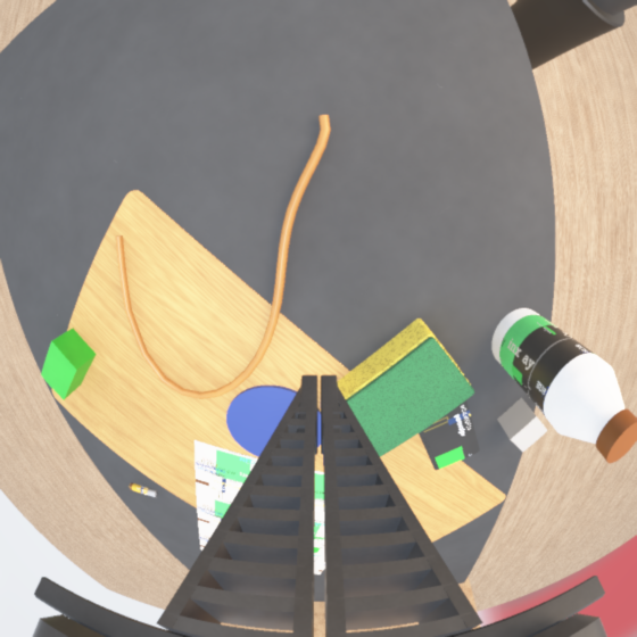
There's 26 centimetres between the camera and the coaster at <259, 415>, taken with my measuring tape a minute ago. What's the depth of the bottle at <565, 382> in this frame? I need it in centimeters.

13.7

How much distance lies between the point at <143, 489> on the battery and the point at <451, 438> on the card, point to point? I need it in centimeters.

38.5

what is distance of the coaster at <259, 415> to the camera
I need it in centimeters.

26

